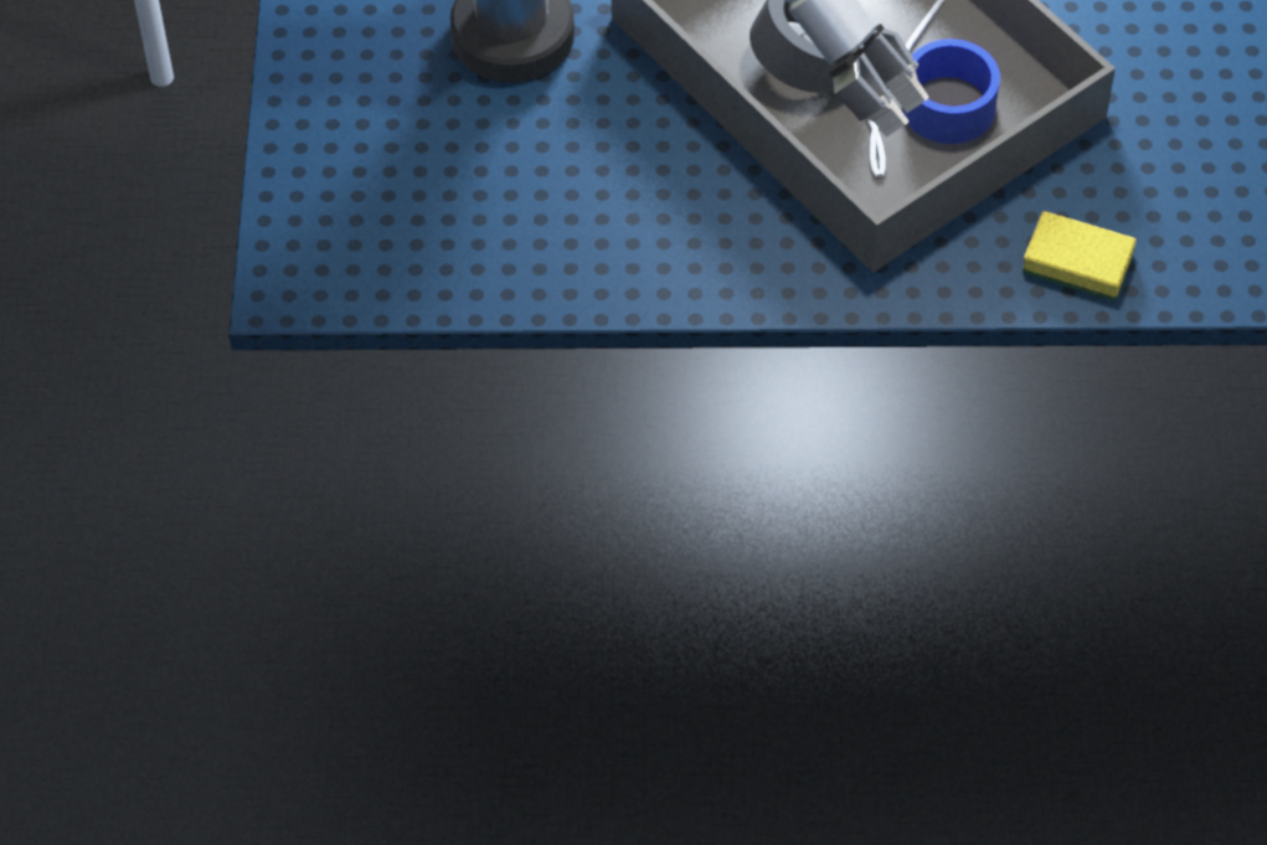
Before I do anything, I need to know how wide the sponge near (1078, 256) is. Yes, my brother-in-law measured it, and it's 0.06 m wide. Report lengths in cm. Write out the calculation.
Real span = 6.0 cm (as stated)
So the width is 6.0 cm.
